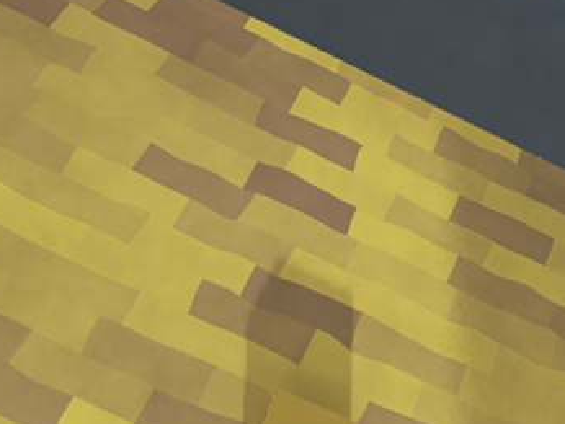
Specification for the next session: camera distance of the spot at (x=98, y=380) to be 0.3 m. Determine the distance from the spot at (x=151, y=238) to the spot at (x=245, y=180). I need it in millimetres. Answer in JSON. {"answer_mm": 57}
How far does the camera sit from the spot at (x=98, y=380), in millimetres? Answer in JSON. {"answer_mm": 252}
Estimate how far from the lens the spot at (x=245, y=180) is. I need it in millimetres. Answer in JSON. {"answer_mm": 298}
